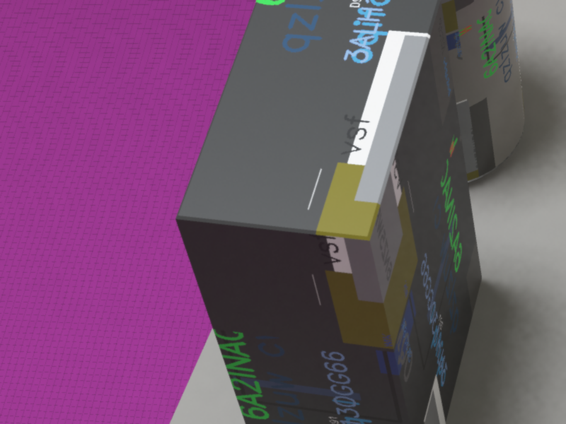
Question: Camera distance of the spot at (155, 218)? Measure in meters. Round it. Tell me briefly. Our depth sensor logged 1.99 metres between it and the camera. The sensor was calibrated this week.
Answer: The stated value is 1.99 metres.

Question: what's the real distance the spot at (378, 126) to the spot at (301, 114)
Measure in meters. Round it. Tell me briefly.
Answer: Straight line: 0.02 metres.

